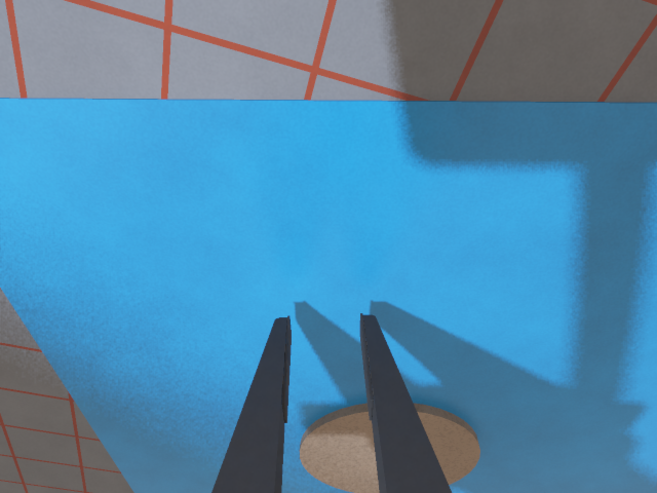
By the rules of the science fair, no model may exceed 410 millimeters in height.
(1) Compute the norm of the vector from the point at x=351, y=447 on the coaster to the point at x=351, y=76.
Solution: 171 millimeters
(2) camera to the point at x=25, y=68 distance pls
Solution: 109 millimeters
